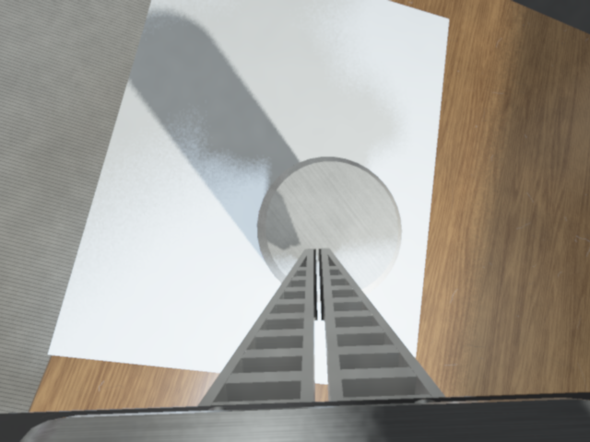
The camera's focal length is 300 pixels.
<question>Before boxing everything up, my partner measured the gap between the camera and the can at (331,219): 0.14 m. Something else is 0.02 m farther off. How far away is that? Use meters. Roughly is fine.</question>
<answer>0.16 m</answer>
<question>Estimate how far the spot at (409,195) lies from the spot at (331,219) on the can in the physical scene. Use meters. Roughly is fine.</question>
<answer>0.15 m</answer>
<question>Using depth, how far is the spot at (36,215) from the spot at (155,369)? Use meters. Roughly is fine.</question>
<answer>1.14 m</answer>
